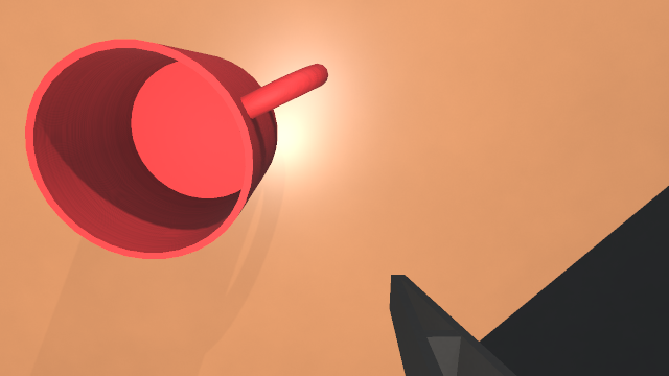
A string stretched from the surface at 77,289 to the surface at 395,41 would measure 25.5cm.
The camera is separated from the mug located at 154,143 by 22.3cm.
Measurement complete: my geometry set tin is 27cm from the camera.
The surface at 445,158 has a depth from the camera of 23.3cm.
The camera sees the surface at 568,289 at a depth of 124.6cm.
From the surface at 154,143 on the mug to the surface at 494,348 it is 138.4cm.
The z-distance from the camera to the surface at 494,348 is 130.2cm.
